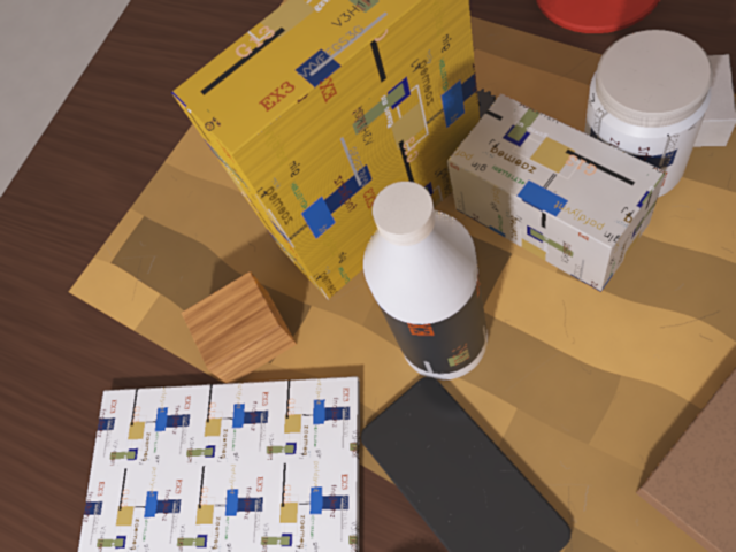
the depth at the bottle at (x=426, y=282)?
Somewhere near 38 cm.
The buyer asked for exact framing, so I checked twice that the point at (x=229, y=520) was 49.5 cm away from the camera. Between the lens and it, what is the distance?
49.5 cm from the camera.
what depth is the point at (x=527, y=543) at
It's 45.3 cm away.
